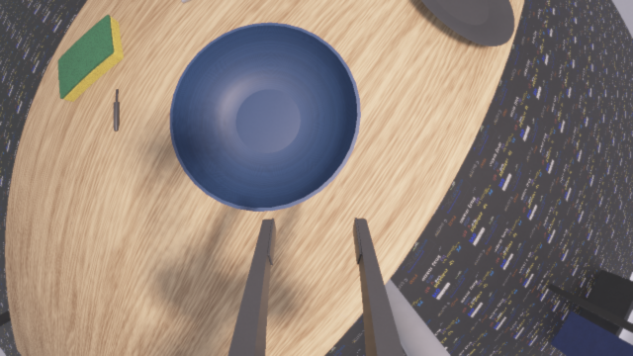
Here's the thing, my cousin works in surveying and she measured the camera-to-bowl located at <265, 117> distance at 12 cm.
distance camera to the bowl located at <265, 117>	12 cm
